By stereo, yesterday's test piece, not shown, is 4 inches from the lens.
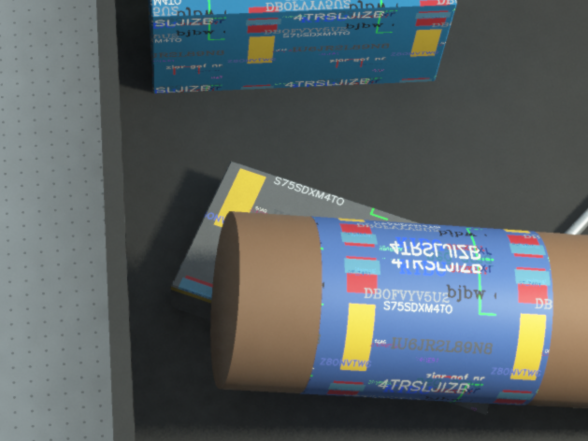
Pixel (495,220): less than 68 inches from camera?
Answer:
Yes.
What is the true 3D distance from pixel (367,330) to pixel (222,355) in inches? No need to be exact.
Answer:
3
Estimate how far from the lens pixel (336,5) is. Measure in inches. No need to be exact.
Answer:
47
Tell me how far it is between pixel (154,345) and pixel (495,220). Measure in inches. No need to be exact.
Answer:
8
